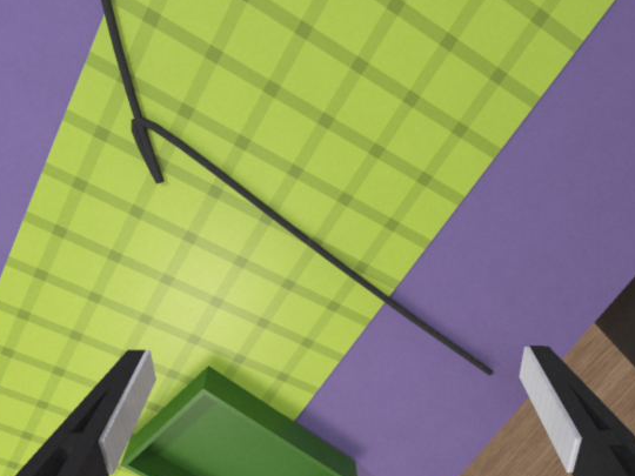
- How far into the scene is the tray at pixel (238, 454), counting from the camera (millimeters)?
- ~450 mm
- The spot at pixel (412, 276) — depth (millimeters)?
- ~384 mm
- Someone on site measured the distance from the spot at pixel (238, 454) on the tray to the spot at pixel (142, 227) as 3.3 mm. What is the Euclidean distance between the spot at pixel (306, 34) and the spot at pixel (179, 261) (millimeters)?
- ~180 mm
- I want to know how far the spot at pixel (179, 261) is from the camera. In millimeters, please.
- ~365 mm
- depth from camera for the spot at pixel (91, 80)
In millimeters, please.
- ~307 mm
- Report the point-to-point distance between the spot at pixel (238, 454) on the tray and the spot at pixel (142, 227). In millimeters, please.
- About 229 mm, going by the photo. Is 3.3 mm a typo?
